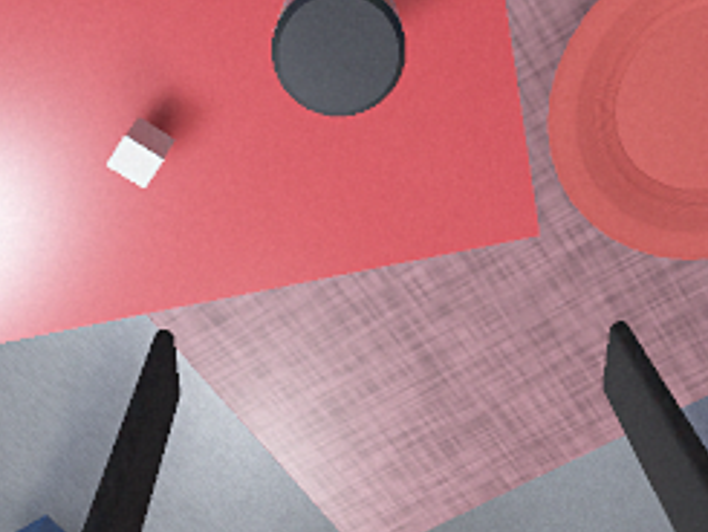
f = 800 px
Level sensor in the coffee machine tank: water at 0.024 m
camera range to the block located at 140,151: 0.49 m
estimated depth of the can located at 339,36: 0.371 m
